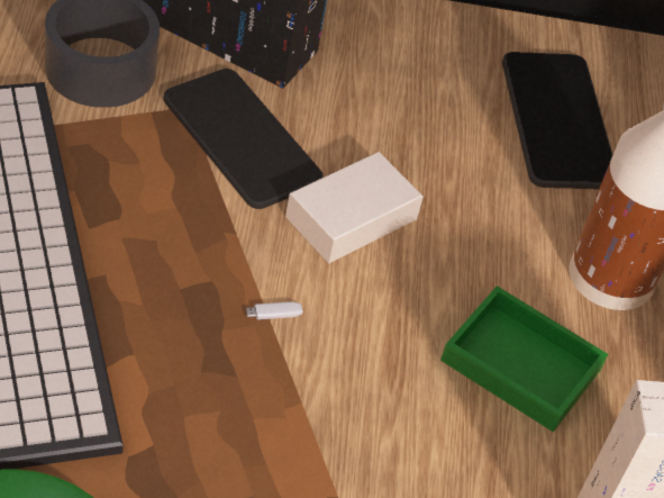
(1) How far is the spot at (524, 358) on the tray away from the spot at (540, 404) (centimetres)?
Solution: 5.7
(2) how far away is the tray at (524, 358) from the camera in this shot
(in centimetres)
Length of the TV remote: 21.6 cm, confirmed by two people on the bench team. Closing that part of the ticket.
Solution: 117.1
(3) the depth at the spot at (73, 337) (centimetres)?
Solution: 110.5
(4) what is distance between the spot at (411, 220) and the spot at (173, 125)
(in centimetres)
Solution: 21.1
